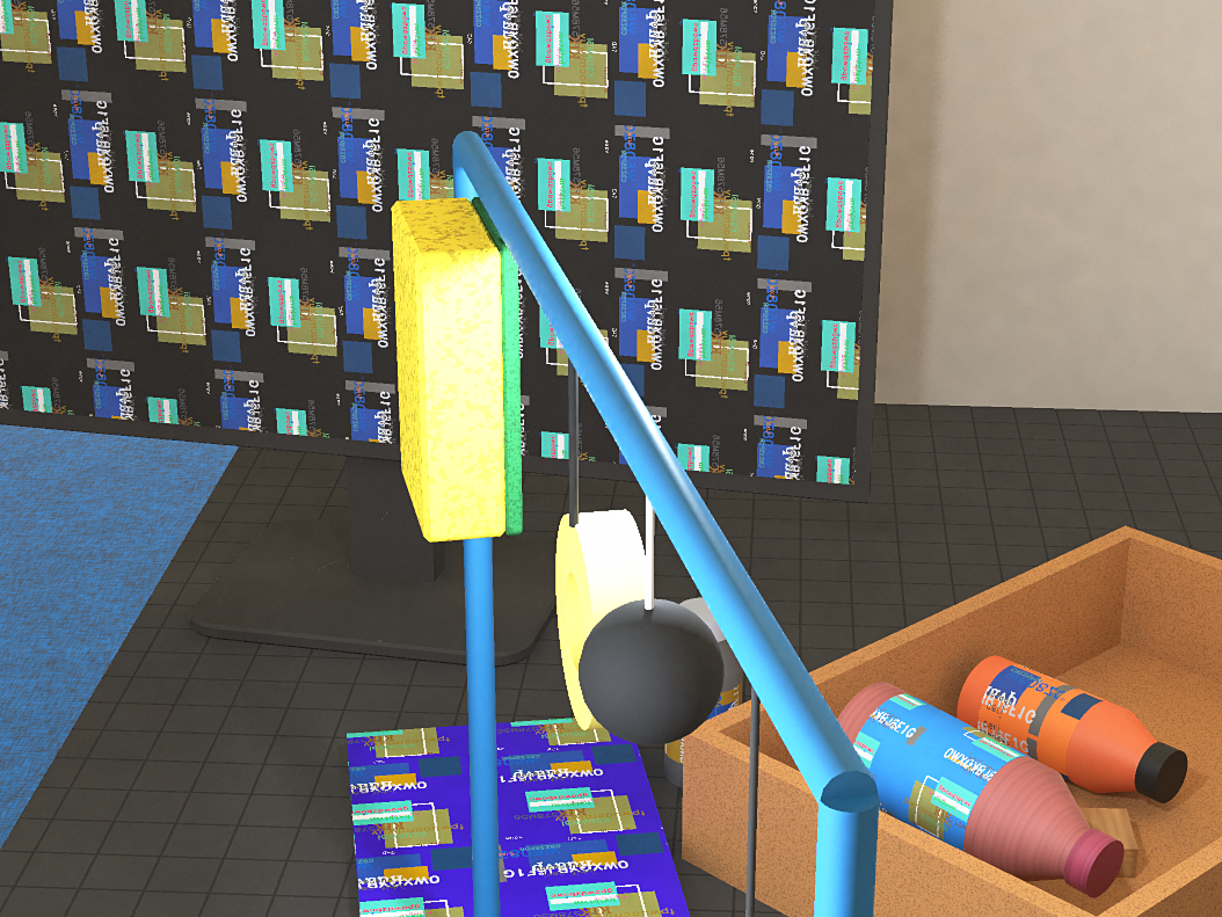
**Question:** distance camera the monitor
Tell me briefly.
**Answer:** The camera is separated from the monitor by 143.8 cm.

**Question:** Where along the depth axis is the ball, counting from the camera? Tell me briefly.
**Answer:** The camera is separated from the ball by 62.8 cm.

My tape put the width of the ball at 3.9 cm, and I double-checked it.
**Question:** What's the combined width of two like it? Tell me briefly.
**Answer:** That would be 7.8 cm.

